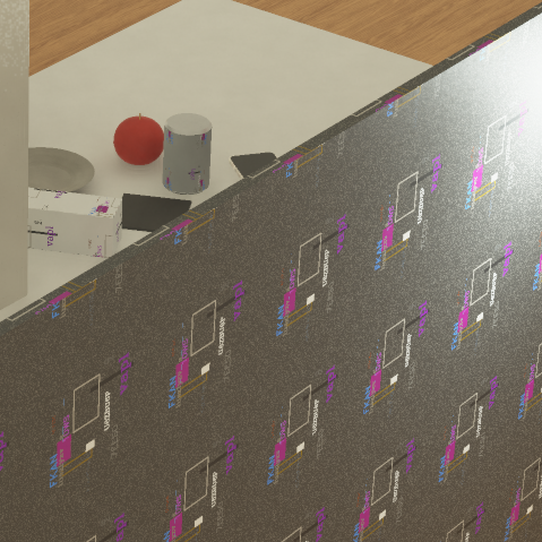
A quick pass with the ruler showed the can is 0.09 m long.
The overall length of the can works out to 0.09 m.
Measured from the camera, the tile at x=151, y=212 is 2.95 m away.
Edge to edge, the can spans 0.05 m.
